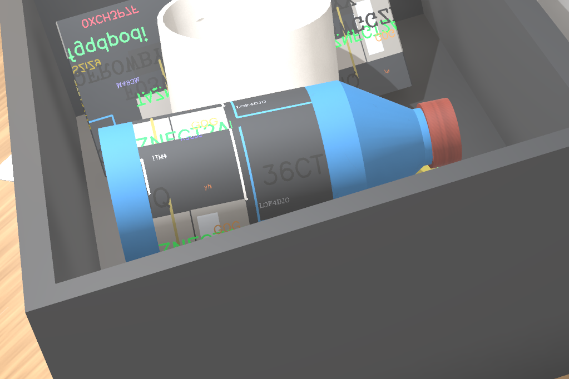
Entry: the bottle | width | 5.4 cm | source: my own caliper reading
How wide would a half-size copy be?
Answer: 2.7 cm
